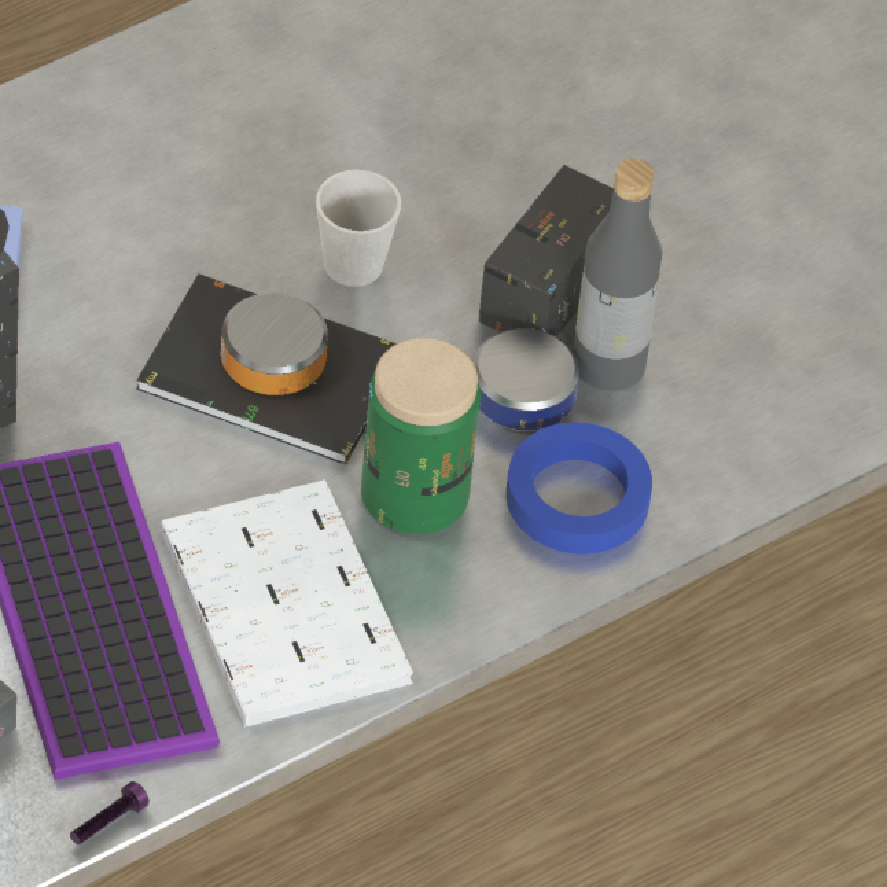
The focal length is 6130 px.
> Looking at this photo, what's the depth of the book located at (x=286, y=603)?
4.76 metres
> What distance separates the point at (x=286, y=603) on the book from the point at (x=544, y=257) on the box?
0.38 metres
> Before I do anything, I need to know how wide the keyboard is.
0.13 metres
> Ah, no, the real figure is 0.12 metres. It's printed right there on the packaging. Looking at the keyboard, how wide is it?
0.12 metres
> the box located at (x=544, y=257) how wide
0.06 metres
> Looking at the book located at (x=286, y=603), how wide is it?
0.13 metres
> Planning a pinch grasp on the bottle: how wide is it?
0.06 metres
